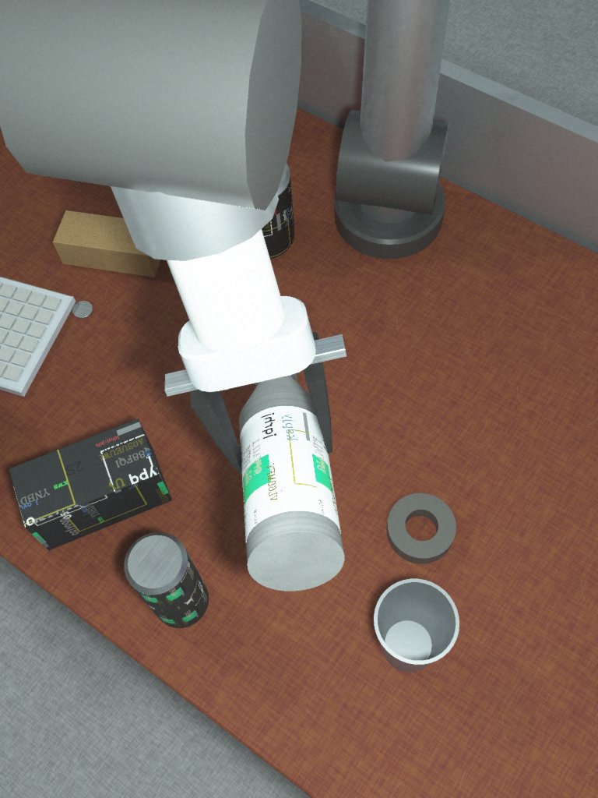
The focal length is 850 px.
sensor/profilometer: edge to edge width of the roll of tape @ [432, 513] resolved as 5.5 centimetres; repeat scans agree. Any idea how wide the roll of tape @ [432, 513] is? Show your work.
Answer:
Physical size = 5.5 cm (from the question)
Answer: 5.5 cm
